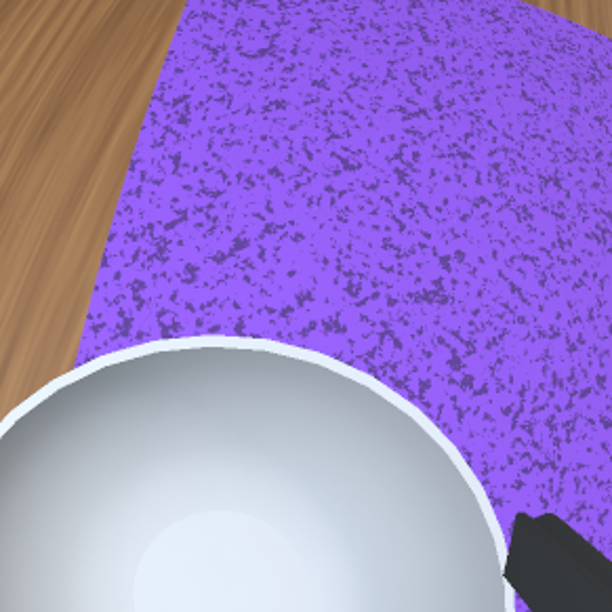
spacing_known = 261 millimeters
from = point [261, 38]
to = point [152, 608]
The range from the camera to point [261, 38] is 255 millimeters.
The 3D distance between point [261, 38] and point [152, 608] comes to 261 millimeters.
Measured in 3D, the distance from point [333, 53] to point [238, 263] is 124 millimeters.
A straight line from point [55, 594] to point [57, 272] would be 127 millimeters long.
